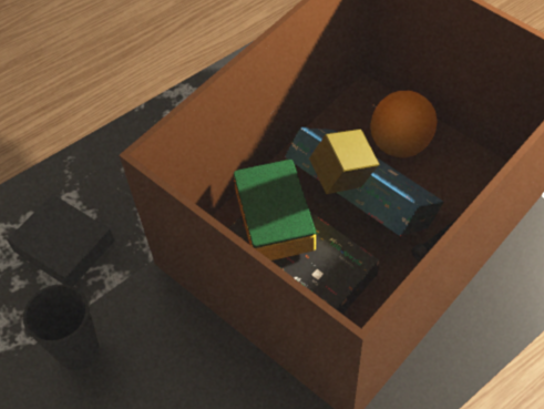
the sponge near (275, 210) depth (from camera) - 0.93 m
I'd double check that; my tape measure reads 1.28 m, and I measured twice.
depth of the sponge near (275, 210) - 1.28 m
